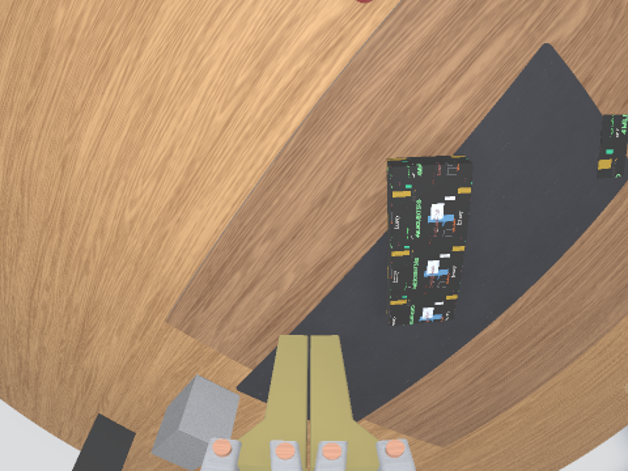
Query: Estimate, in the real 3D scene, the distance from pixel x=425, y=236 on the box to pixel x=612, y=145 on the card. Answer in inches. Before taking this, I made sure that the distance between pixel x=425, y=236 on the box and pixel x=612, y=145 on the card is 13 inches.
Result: 13 inches
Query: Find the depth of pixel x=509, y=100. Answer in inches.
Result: 14.5 inches
